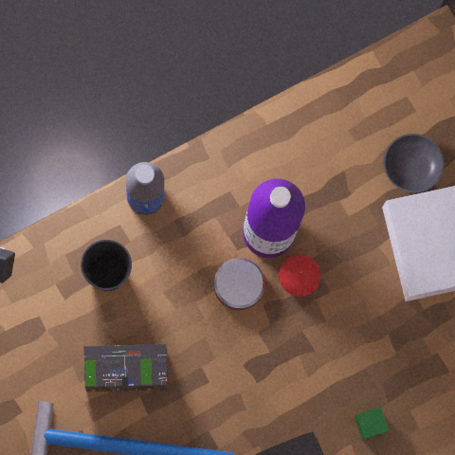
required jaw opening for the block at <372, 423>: 5 centimetres
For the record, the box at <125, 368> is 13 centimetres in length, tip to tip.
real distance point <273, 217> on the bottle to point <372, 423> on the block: 40 centimetres
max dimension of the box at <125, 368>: 13 centimetres
